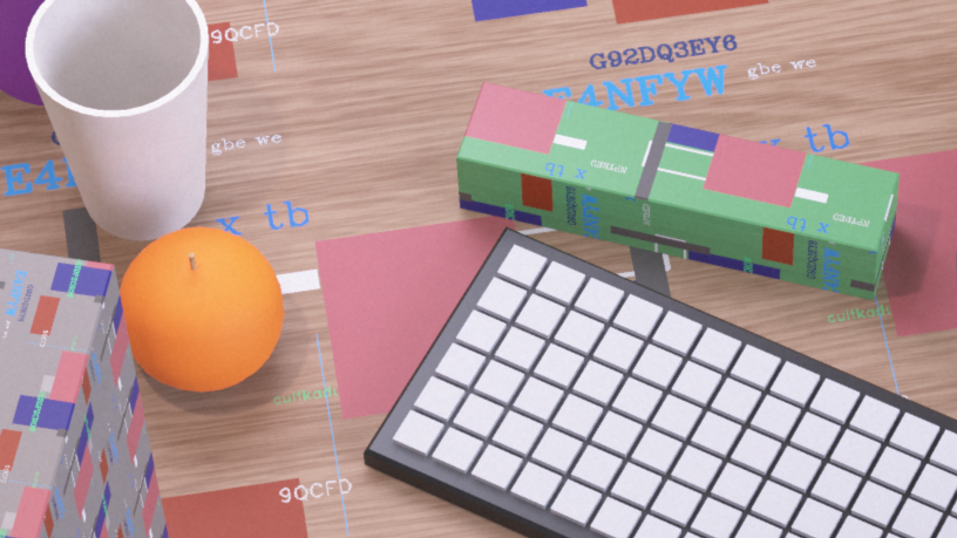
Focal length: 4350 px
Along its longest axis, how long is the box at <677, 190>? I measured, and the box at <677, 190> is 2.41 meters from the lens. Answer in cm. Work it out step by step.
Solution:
Distance = 241.0 cm, as given
Edge pixels: (462, 142), (890, 238)
Size in pixels = √((890 − 462)² + (238 − 142)²) = 439 px
True size = distance × size in pixels / focal length = 241.0 × 439 / 4350 = 24.3 cm
